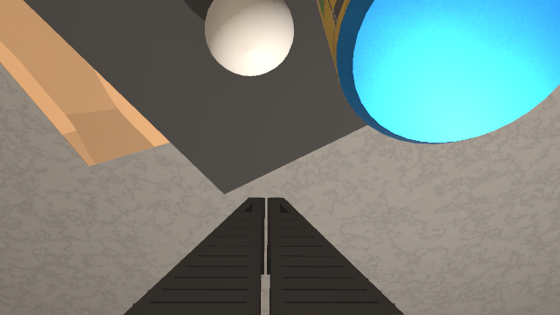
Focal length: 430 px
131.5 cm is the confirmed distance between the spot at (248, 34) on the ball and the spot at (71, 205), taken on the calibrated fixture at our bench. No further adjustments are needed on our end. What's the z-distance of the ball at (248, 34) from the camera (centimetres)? Approx. 16.3 cm
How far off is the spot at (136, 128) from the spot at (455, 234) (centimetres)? Approx. 145 cm
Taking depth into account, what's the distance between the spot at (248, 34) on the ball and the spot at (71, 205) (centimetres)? 131.5 cm
